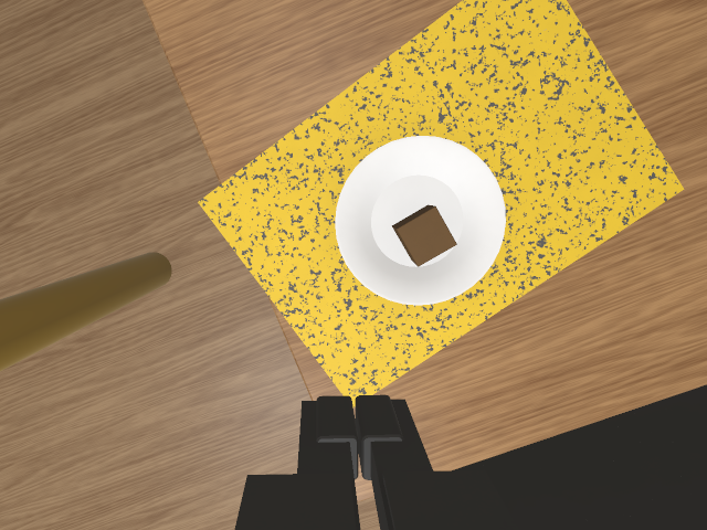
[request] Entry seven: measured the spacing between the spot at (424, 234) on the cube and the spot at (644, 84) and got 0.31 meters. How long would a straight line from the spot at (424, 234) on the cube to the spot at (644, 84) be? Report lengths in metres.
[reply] I get 0.31 meters.
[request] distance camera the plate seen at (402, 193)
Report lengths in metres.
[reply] The camera is 0.57 meters from the plate seen at (402, 193).
